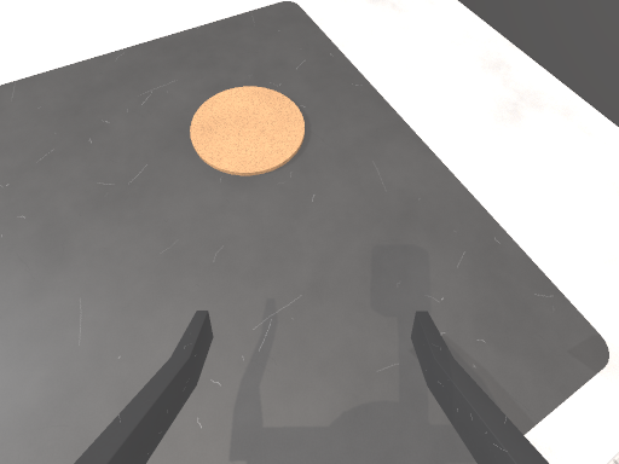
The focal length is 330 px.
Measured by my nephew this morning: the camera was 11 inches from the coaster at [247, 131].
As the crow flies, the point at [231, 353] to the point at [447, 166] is 9 inches.
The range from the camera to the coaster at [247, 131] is 11 inches.
